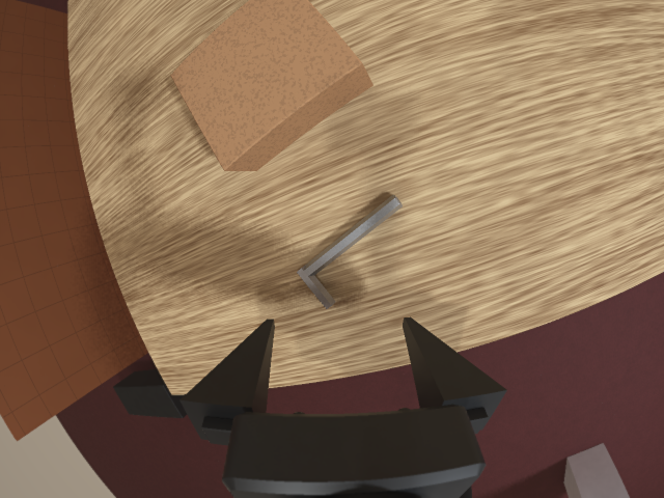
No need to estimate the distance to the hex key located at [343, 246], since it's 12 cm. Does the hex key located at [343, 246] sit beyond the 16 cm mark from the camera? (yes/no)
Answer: no
